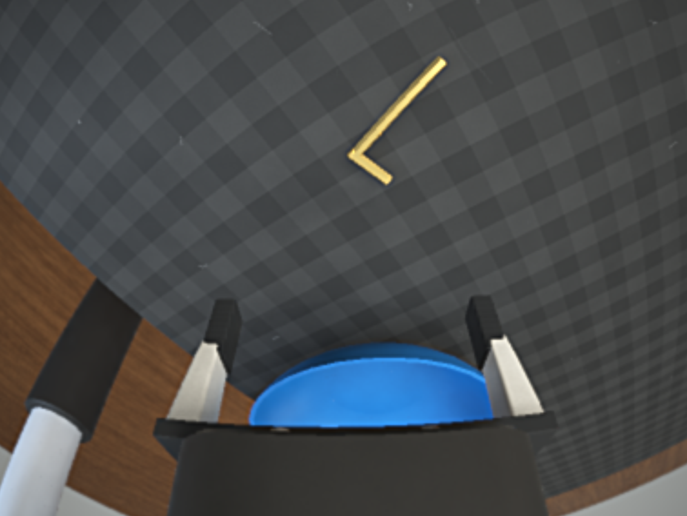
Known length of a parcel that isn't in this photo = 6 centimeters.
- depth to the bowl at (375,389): 29 centimeters
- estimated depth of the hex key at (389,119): 17 centimeters
